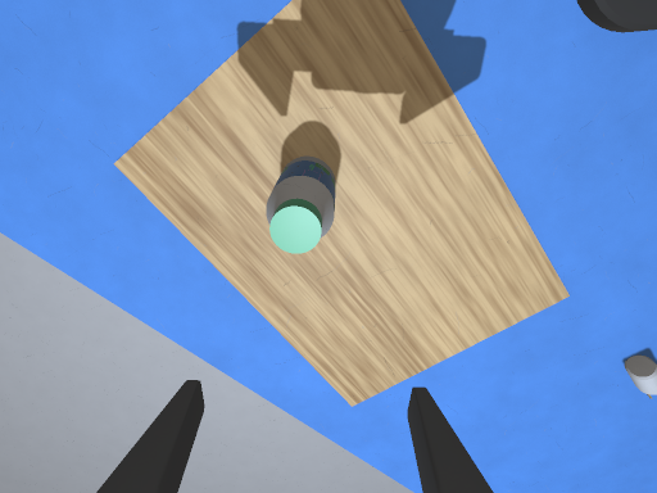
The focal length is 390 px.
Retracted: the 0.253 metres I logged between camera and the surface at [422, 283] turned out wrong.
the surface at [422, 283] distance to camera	0.345 metres
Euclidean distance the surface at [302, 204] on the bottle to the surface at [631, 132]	0.254 metres
